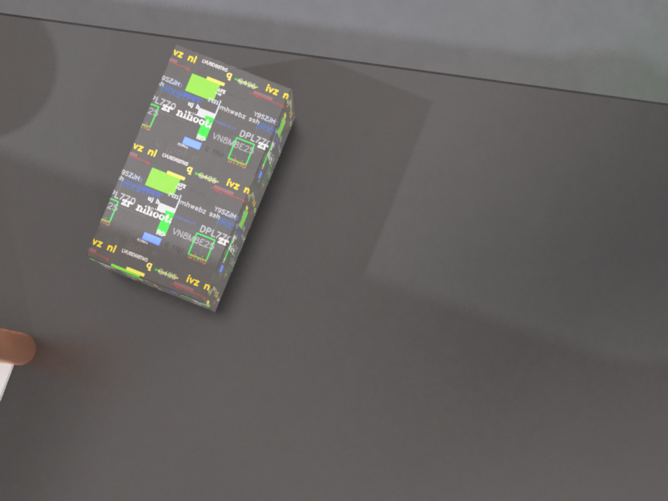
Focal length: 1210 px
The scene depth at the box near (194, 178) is 66.5 centimeters.
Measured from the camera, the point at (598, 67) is 138.1 centimeters away.
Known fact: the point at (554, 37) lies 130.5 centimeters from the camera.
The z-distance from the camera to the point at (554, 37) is 130.5 centimeters.
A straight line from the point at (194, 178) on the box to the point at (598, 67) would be 78 centimeters long.
